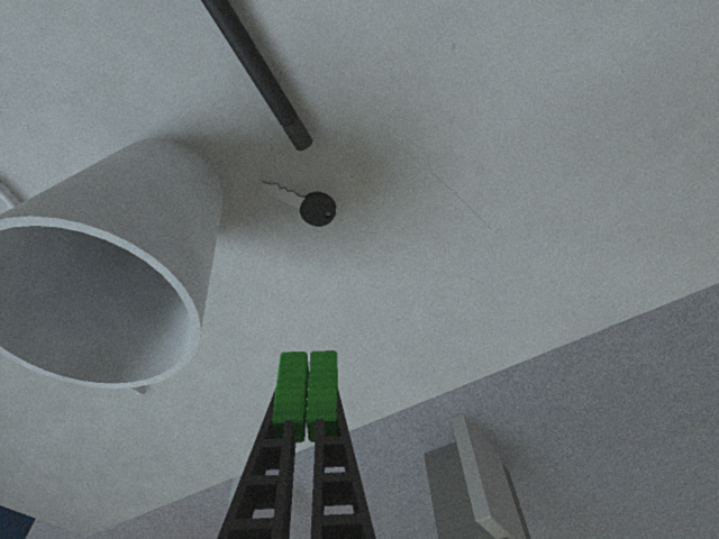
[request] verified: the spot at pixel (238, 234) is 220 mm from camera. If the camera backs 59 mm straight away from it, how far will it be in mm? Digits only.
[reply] 279
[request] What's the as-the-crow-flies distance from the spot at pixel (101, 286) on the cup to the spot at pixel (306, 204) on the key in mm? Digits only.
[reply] 96
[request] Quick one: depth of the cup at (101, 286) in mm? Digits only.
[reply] 178
